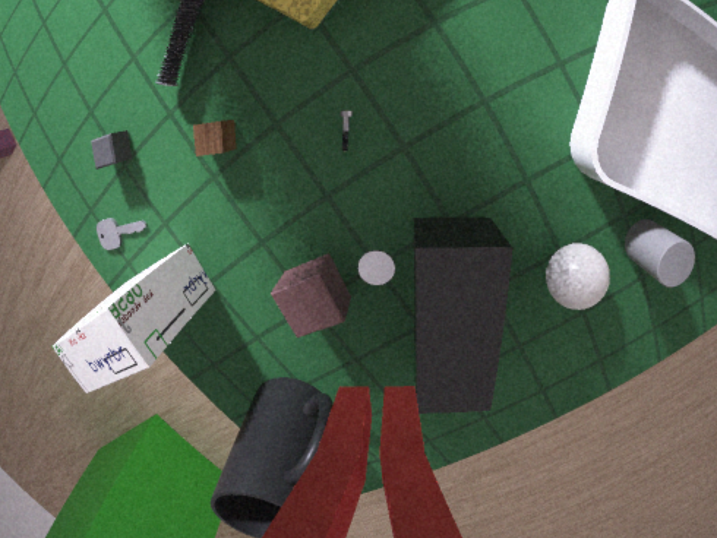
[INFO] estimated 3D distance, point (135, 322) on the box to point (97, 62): 197 mm
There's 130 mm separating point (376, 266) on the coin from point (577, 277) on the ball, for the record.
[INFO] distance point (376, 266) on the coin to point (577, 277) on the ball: 130 mm
